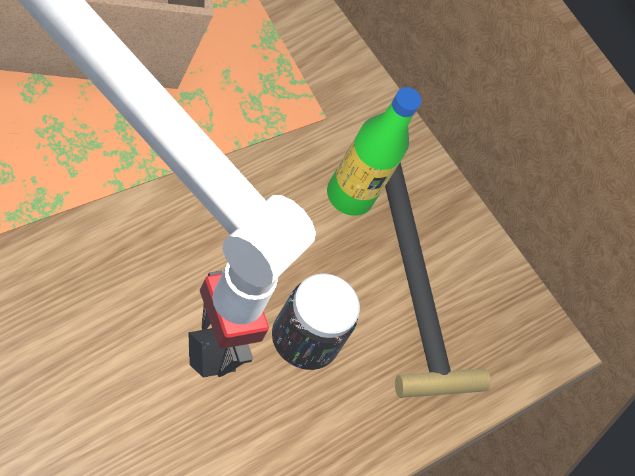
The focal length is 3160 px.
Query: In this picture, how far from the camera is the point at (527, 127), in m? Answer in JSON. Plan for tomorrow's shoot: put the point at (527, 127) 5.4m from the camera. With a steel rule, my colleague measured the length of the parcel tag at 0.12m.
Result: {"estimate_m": 4.01}
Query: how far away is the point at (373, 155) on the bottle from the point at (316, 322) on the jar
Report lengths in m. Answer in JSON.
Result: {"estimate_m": 0.22}
